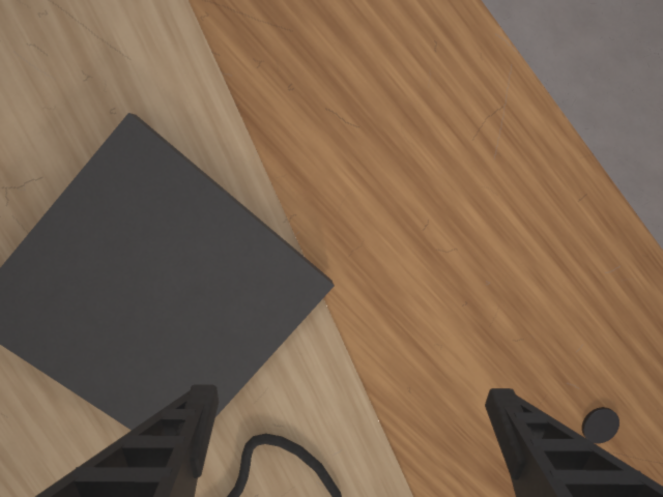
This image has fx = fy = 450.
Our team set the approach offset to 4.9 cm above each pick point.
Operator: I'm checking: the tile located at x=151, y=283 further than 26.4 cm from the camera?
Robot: no
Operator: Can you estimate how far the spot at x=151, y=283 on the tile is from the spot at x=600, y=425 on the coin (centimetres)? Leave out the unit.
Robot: 21
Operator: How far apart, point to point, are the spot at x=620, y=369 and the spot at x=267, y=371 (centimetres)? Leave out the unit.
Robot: 16.2
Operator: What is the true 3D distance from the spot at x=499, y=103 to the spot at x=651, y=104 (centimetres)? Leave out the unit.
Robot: 46.7
